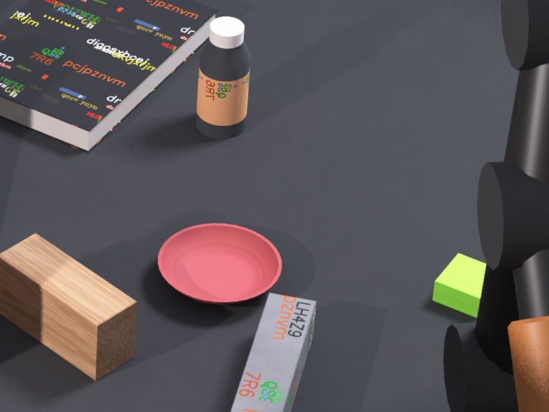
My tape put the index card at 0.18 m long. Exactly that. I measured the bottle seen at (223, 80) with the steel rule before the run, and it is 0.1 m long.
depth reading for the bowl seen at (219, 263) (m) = 2.28
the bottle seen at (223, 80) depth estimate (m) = 2.37
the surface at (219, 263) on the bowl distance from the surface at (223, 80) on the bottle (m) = 0.17
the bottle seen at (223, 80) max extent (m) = 0.1
